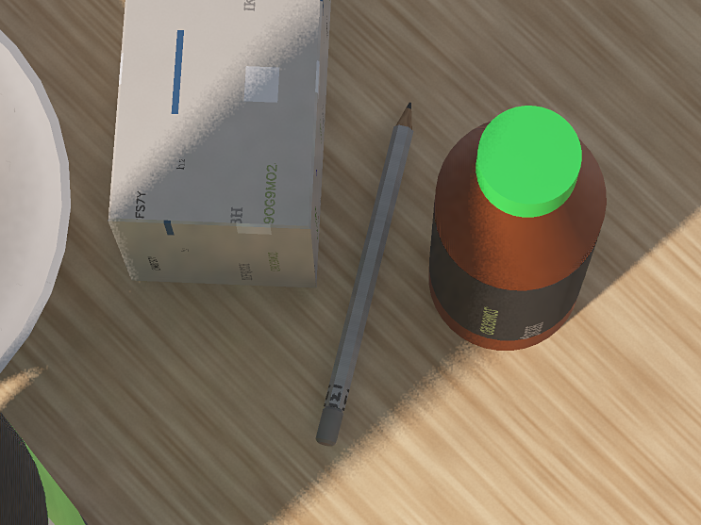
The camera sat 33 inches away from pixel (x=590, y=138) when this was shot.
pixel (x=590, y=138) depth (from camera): 33 inches
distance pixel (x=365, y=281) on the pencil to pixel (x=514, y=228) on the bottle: 4.8 inches
